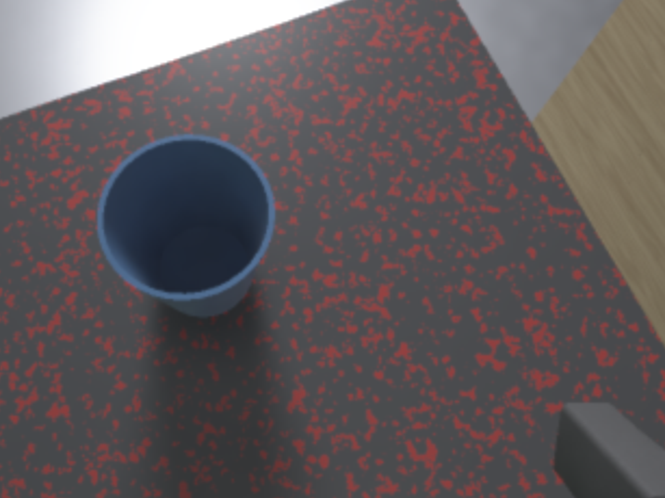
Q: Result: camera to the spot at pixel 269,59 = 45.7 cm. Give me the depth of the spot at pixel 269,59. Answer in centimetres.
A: 45.7 cm
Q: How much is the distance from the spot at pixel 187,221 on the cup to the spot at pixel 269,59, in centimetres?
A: approx. 14.2 cm
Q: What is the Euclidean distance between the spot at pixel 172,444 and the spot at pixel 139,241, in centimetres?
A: approx. 12.3 cm
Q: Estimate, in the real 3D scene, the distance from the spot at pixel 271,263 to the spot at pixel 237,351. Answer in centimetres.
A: approx. 6.2 cm
